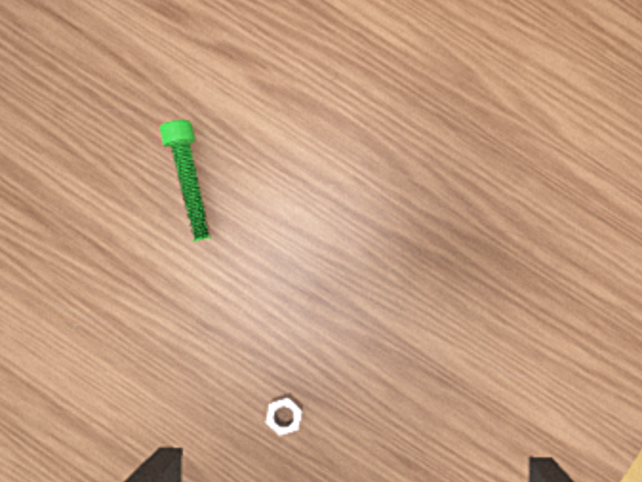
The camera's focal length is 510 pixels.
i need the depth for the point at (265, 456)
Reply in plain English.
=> The camera is 32.2 cm from the point at (265, 456).
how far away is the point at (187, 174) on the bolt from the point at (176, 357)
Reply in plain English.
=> roughly 11.2 cm
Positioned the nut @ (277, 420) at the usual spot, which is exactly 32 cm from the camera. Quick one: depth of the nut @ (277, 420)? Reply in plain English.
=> That's 32 cm.
